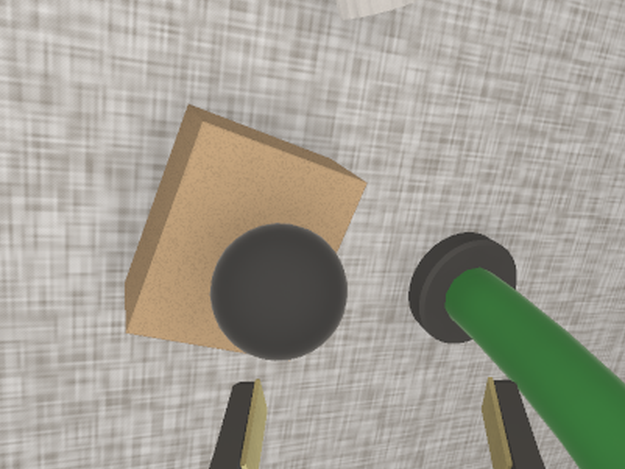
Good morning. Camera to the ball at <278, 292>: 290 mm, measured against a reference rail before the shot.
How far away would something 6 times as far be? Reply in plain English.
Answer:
It works out to 1740 mm.
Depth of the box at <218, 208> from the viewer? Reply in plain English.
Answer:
That's 345 mm.
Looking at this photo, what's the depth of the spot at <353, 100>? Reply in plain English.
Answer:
That's 430 mm.
